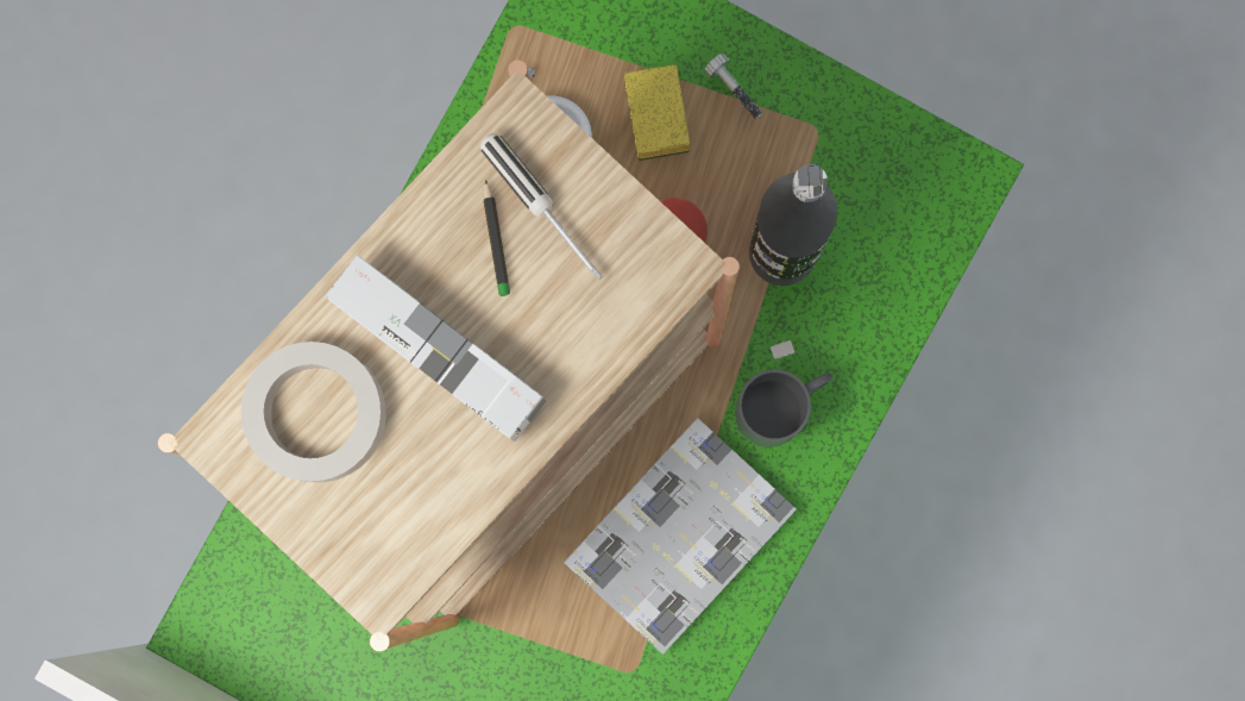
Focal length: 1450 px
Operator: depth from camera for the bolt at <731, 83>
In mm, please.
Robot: 1585
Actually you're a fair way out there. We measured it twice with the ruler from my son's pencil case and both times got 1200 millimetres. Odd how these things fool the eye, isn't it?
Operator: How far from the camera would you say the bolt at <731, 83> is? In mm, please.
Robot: 1200
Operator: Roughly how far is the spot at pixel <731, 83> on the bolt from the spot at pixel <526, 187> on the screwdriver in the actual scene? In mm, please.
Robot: 376
